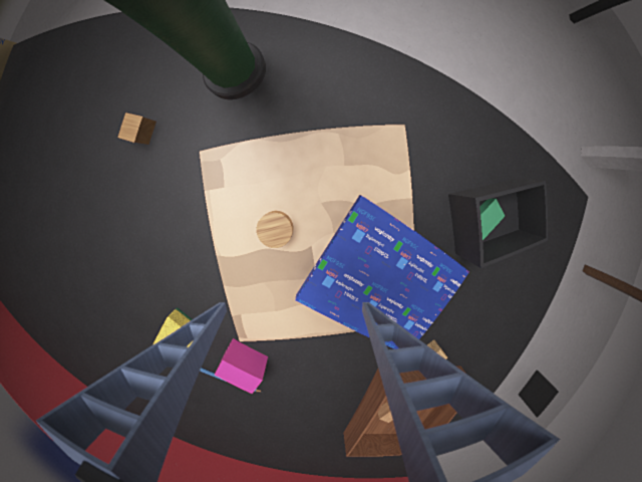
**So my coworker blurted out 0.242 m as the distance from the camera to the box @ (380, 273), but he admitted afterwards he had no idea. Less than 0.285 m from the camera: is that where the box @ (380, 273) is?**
no

